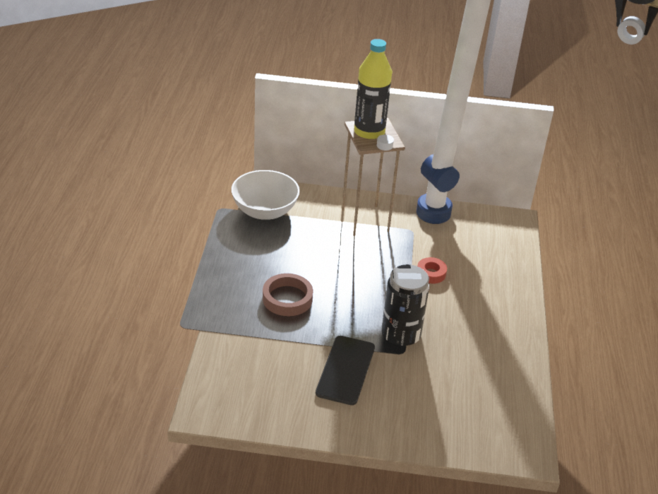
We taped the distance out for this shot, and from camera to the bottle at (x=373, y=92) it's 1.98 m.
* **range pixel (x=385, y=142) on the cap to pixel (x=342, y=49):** 2.56 m.
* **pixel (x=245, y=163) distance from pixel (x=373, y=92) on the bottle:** 1.8 m.
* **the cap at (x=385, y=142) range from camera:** 2.01 m.
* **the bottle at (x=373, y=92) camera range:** 1.98 m.
